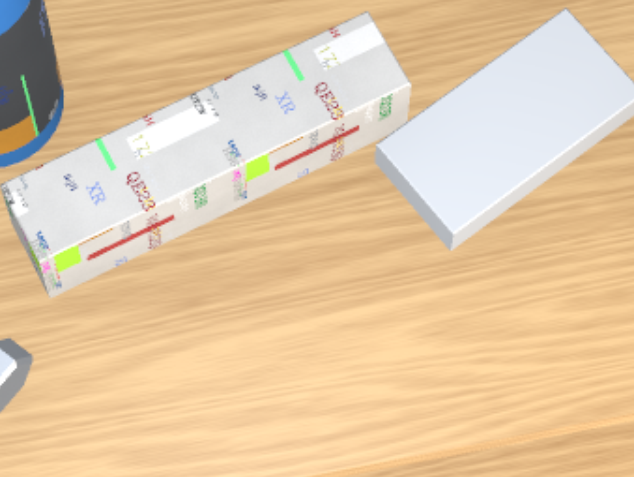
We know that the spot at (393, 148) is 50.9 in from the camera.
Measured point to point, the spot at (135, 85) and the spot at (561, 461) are 15.5 in apart.
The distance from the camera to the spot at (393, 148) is 50.9 in.
